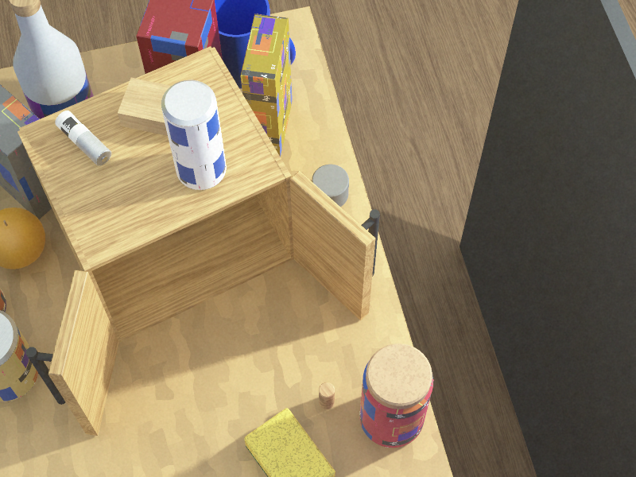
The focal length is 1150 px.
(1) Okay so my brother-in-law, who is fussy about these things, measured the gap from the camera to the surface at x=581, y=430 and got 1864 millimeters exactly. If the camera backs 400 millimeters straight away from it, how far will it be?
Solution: 2264 millimeters
